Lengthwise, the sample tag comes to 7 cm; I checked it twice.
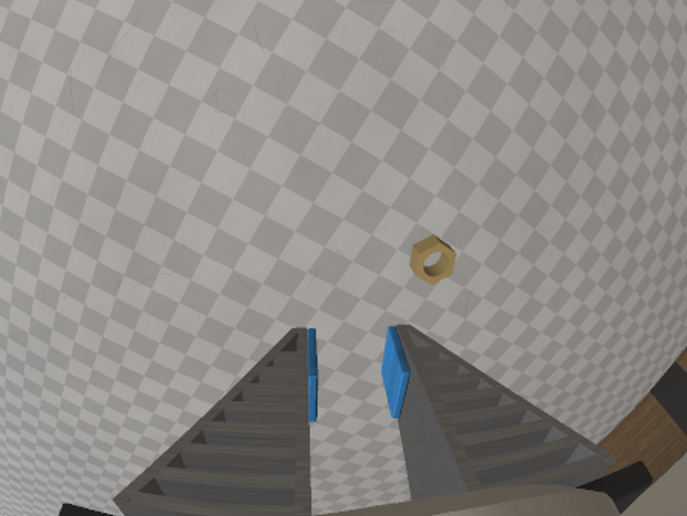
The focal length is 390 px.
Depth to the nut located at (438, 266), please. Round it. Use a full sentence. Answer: The depth of the nut located at (438, 266) is 16 cm.
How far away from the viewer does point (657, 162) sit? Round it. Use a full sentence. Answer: In camera coordinates, point (657, 162) has a depth of 16 cm.
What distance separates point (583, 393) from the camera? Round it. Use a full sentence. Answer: In camera coordinates, point (583, 393) has a depth of 23 cm.
